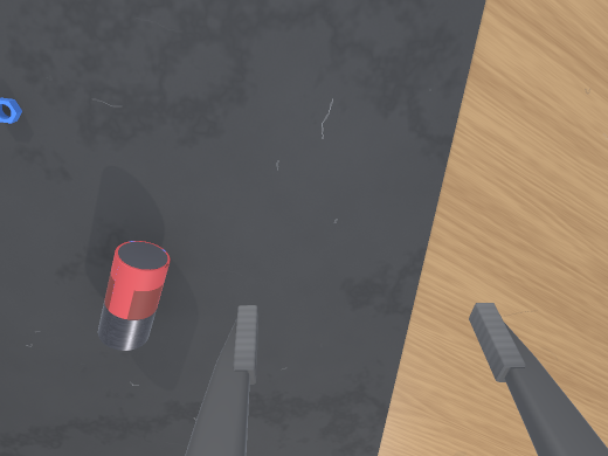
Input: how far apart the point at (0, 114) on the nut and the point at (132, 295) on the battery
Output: Close to 99 millimetres.
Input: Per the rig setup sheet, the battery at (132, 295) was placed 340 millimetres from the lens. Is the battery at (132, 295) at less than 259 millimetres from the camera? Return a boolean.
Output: false
